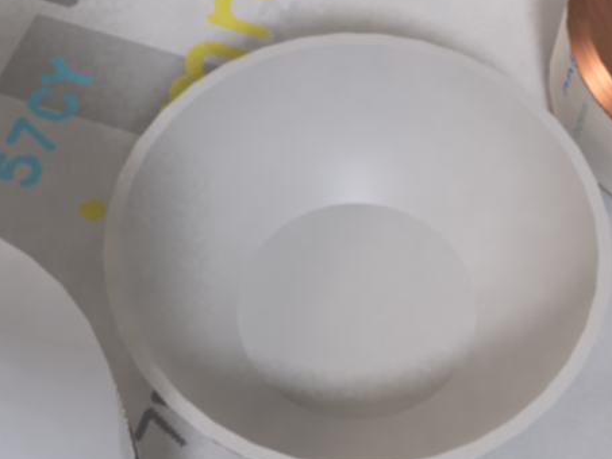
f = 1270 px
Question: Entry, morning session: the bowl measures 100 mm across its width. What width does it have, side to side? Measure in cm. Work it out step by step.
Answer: Real span ≈ 10.0 cm (given)
Answer: 10.0 cm
